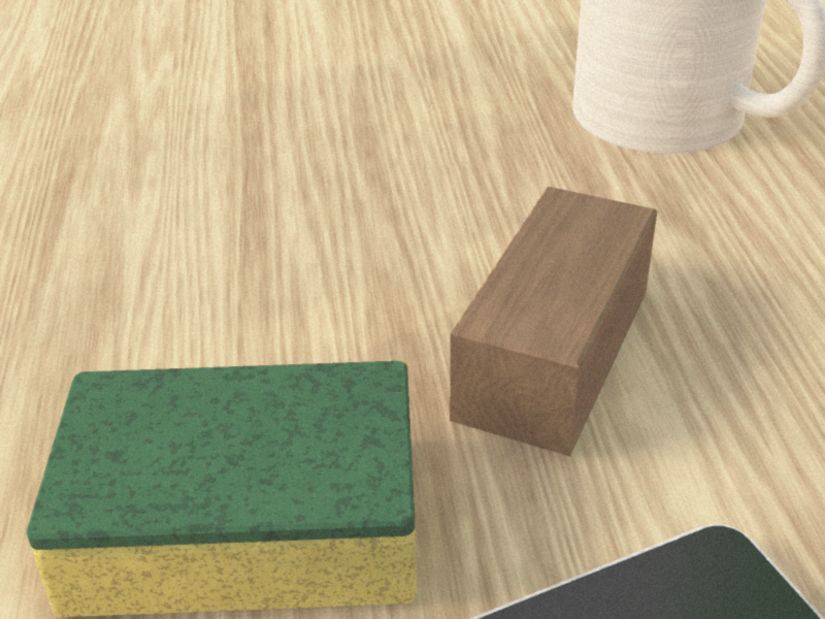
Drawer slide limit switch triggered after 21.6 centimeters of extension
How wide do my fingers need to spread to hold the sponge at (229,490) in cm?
9.8 centimeters
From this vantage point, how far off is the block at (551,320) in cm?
34.1 centimeters
